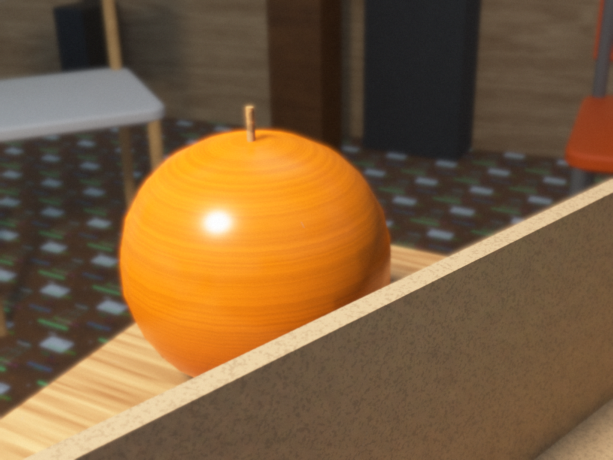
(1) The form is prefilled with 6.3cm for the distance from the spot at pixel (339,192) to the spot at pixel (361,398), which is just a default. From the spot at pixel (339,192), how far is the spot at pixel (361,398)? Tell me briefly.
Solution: About 8.3cm, straight-line.
